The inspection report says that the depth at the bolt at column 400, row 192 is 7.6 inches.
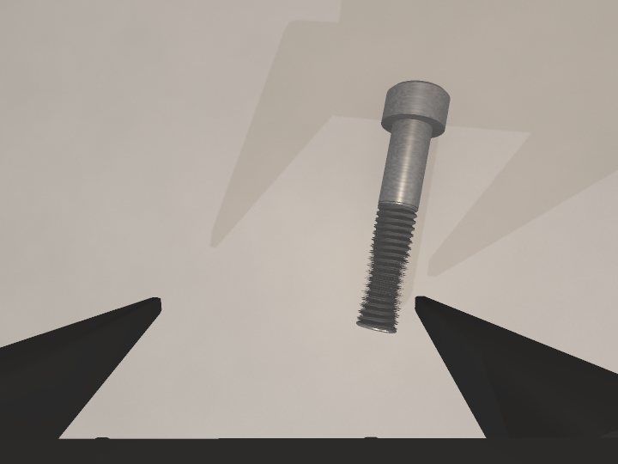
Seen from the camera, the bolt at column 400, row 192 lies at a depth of 7.6 inches.
